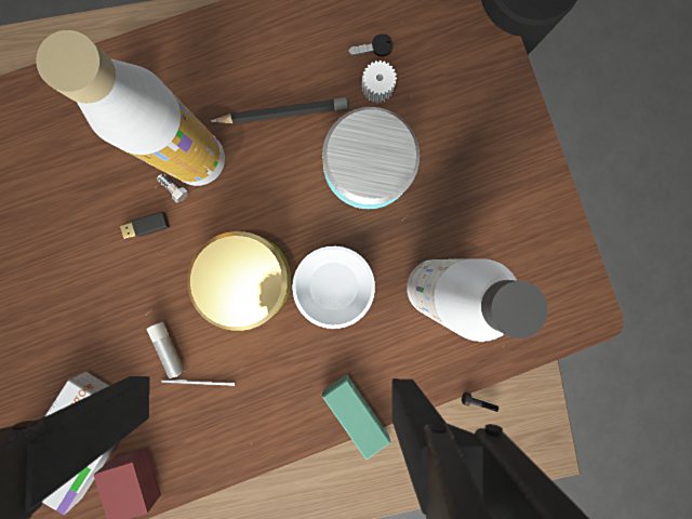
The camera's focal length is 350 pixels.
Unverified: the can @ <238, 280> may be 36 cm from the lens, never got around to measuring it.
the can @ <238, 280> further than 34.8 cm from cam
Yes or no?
no
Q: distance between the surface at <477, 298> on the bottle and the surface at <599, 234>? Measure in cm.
~107.5 cm
